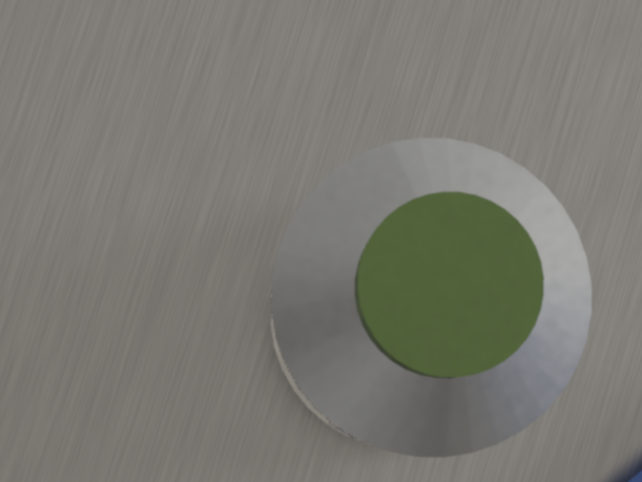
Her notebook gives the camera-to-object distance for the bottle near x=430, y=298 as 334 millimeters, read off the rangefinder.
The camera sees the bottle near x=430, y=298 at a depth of 334 millimeters.
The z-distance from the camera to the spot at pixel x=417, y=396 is 355 millimeters.
